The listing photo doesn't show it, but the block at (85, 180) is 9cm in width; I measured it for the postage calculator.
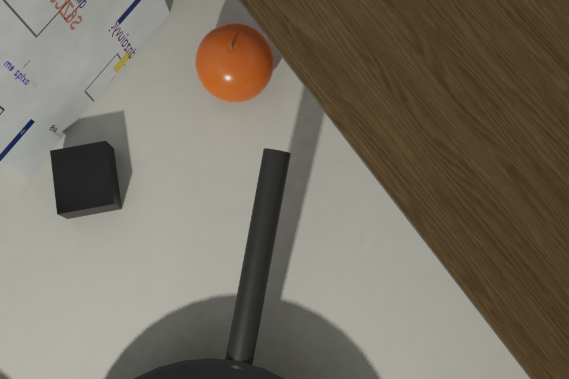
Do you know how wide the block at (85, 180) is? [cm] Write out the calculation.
True span = 9.0 cm, as given
There's nothing to calculate: the width is 9.0 cm.
